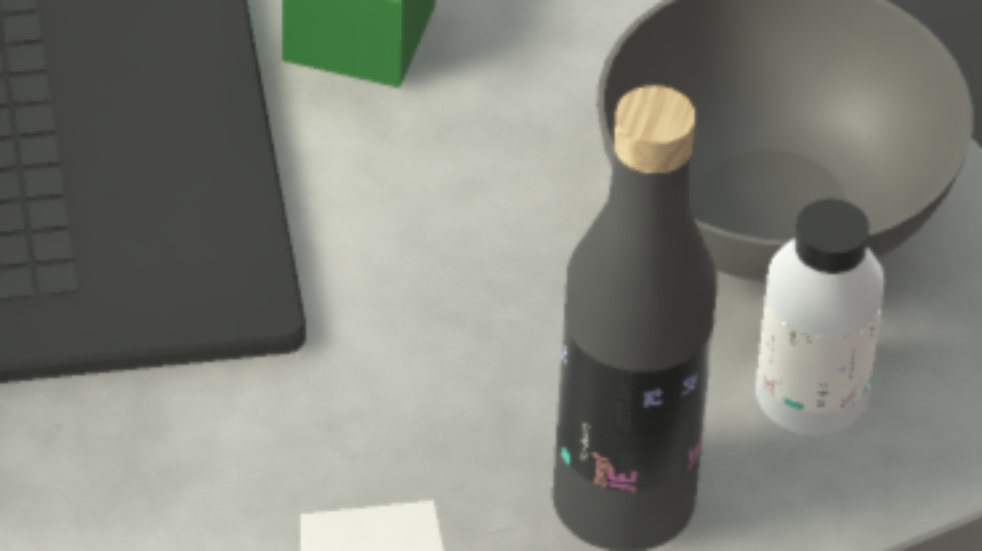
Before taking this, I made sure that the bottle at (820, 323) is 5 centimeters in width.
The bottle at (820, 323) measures 5 centimeters across.
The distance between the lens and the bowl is 229 centimeters.
